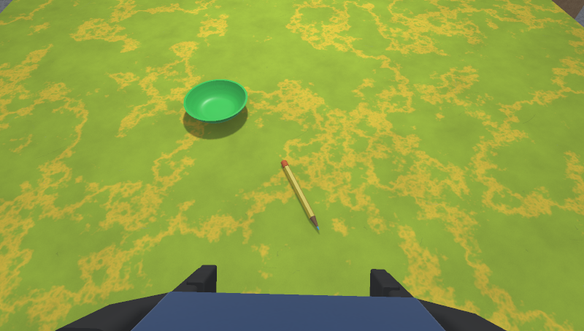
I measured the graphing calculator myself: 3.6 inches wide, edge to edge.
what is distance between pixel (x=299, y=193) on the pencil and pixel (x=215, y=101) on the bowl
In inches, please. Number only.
8.5

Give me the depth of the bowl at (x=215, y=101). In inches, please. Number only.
20.5

